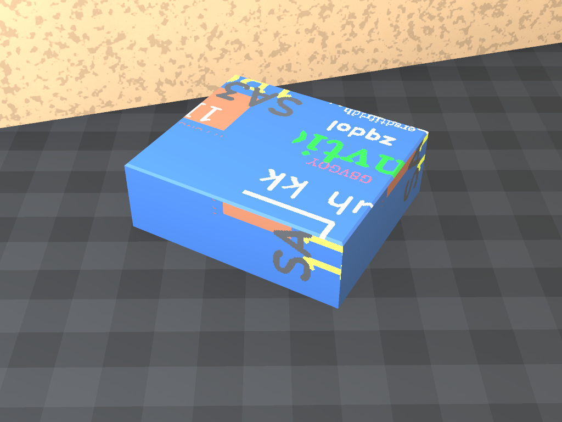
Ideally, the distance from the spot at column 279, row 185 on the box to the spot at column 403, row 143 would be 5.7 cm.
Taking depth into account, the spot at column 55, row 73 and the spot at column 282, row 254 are 13.7 cm apart.
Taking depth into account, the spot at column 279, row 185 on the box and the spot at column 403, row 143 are 5.1 cm apart.
